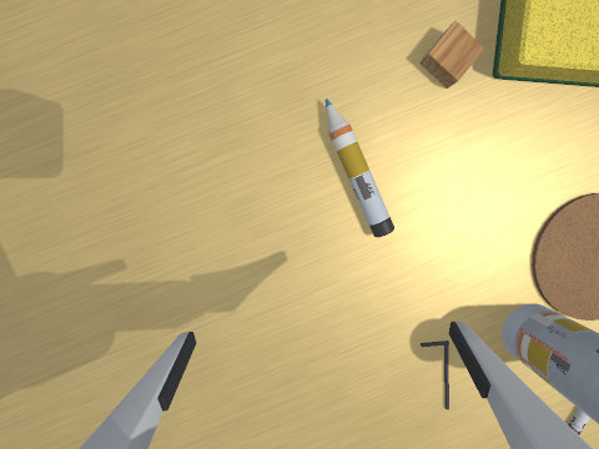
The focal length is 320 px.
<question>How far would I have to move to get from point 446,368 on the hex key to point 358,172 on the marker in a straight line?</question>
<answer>17 centimetres</answer>
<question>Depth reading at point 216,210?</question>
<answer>23 centimetres</answer>
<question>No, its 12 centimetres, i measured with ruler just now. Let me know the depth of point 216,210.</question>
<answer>12 centimetres</answer>
